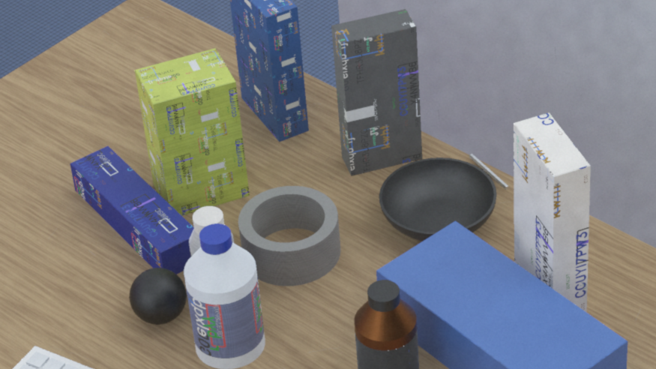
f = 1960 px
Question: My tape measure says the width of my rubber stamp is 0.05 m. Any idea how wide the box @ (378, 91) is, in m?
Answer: roughly 0.09 m

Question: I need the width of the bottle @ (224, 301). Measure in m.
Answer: roughly 0.07 m

